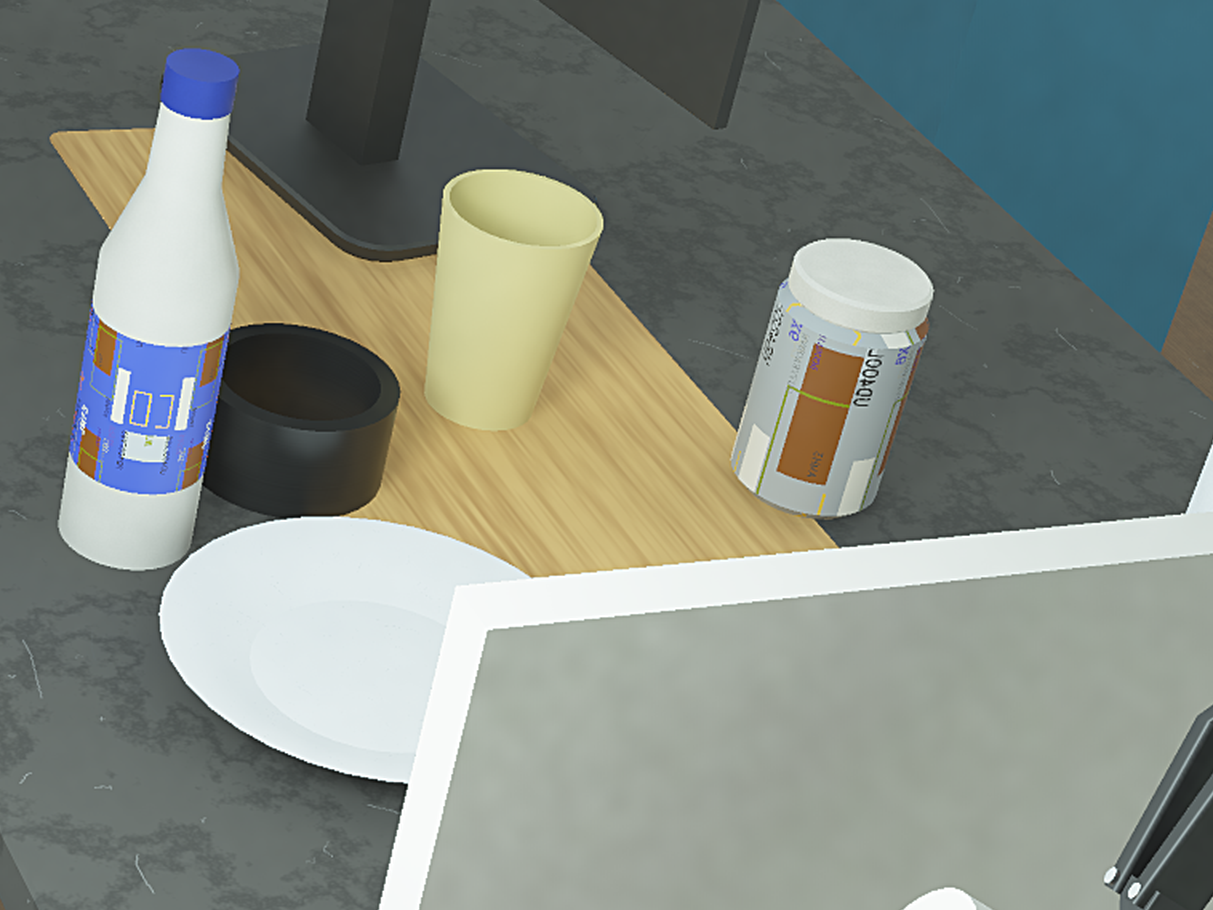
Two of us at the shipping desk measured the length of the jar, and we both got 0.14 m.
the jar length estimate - 0.14 m
